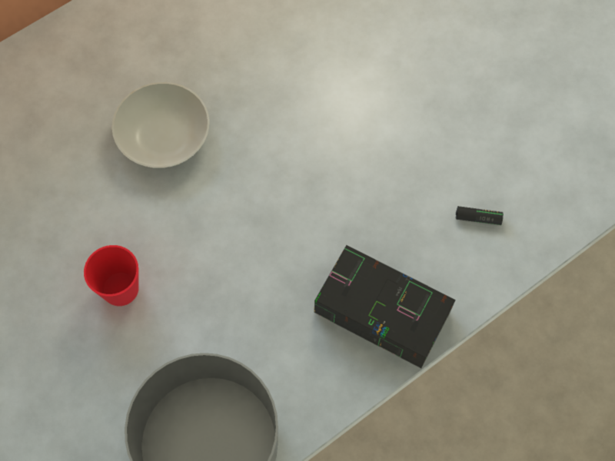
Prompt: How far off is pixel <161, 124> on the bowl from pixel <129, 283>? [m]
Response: 0.27 meters

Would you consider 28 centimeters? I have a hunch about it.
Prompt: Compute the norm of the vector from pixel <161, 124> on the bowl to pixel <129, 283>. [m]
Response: 0.27 meters

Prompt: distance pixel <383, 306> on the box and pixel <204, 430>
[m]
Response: 0.31 meters

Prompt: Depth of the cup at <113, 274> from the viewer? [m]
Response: 1.5 meters

